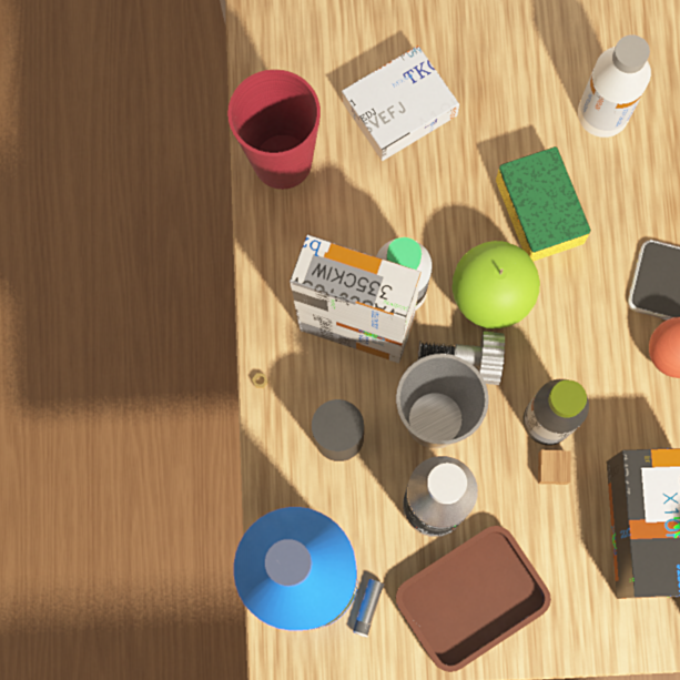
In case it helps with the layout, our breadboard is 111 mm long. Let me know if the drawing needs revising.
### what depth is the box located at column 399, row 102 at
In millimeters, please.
1151 mm.

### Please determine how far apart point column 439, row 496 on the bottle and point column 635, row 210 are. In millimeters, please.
400 mm.

